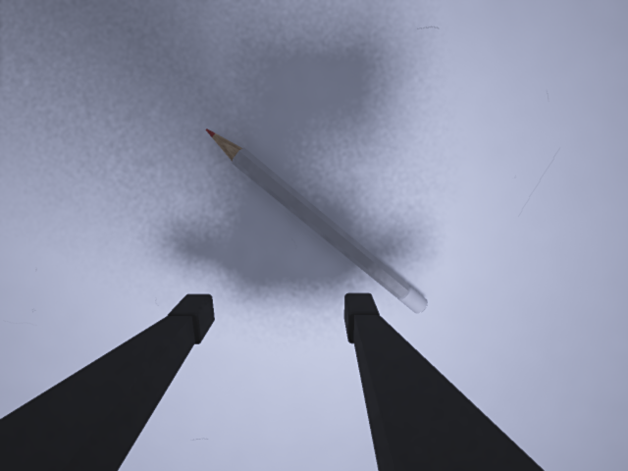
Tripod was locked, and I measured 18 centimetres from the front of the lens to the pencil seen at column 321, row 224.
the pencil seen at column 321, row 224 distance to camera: 18 centimetres
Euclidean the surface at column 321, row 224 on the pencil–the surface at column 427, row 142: 8 centimetres
